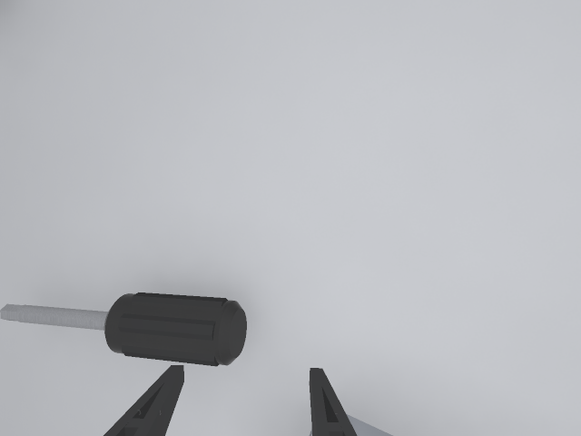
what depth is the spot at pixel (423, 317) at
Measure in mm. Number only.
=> 147
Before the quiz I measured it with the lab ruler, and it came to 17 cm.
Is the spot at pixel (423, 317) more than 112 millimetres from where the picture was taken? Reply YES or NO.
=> YES
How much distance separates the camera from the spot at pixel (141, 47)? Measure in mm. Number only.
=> 194
